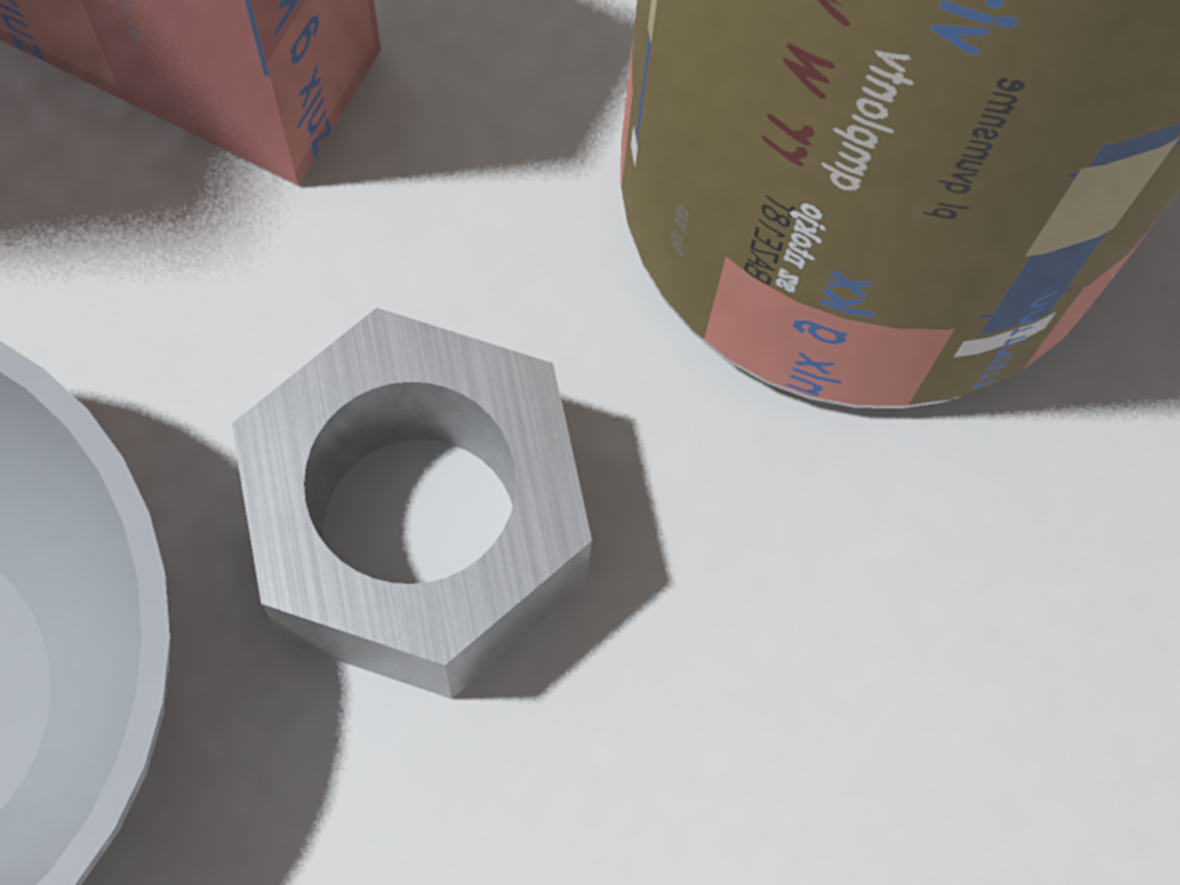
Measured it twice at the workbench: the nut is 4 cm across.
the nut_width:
4 cm
